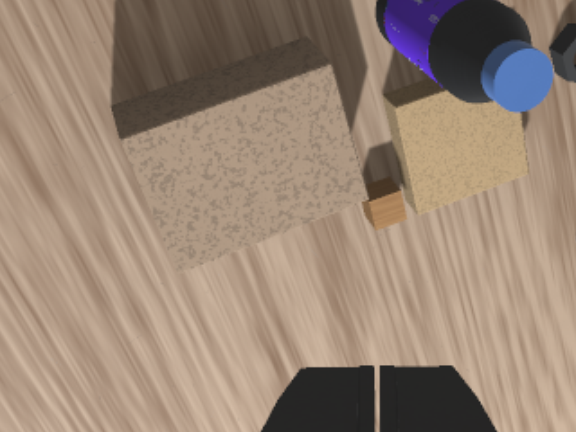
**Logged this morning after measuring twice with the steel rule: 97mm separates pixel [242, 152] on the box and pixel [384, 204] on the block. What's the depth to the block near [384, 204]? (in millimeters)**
485

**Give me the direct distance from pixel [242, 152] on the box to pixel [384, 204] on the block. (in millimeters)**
97

